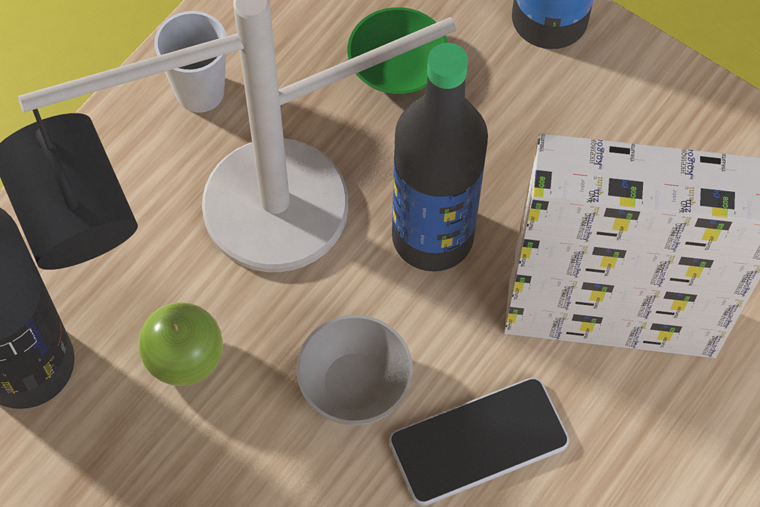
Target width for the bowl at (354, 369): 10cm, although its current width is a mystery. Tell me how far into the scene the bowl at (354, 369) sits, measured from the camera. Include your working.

Actual size ≈ 10.0 cm
Edge pixels: (296, 369), (412, 369)
Apparent size = 412 − 296 = 116 px
Focal length ≈ 1570 px
Depth = focal length × actual size / apparent size = 1570 × 10.0 / 116 = 135.3 cm
